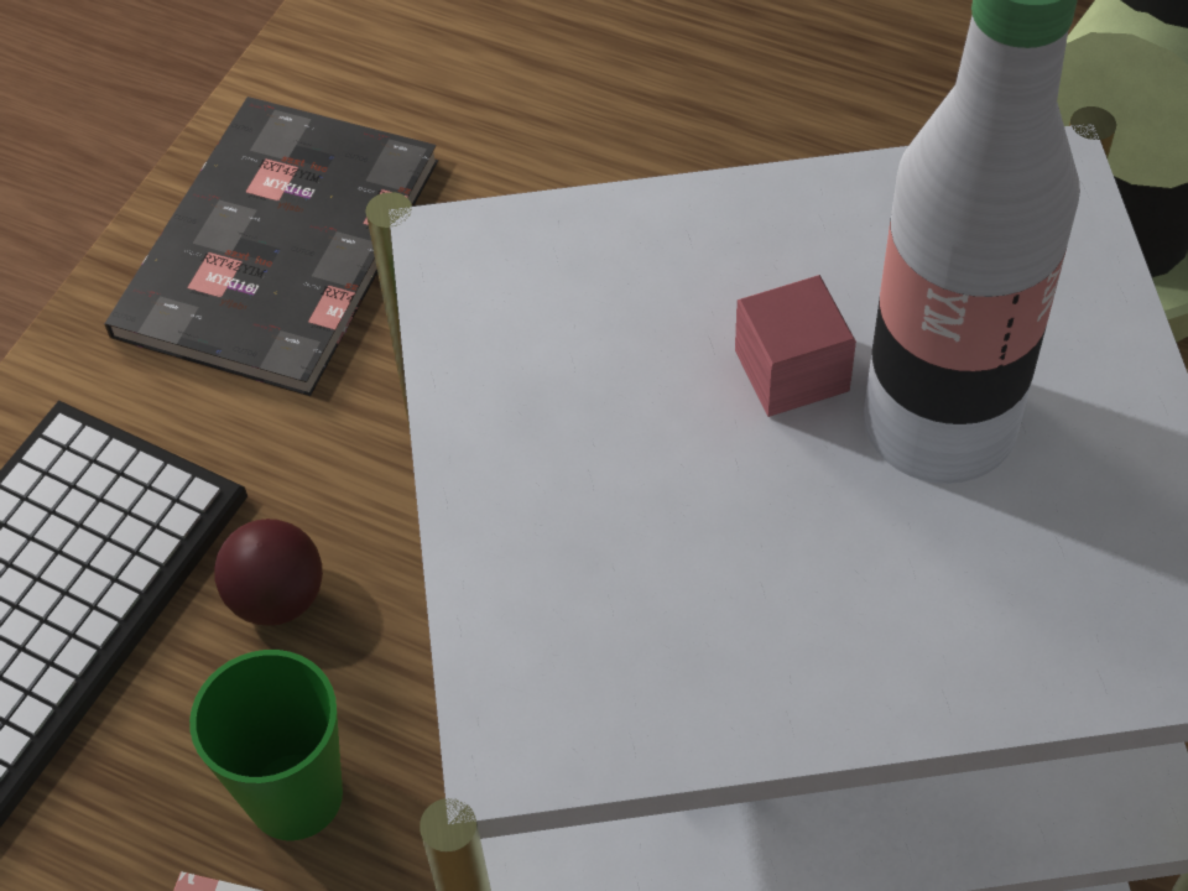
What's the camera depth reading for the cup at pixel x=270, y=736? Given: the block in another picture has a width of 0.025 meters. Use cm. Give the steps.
True size: about 6.6 cm
Edges: (197, 750), (338, 740)
Apparent size = sqrt((338 - 197)^2 + (750 - 740)^2) = 141 px
Focal length: about 1950 px
Depth = focal length * true size / apparent size = 1950 * 6.6 / 141 = 91.3 cm
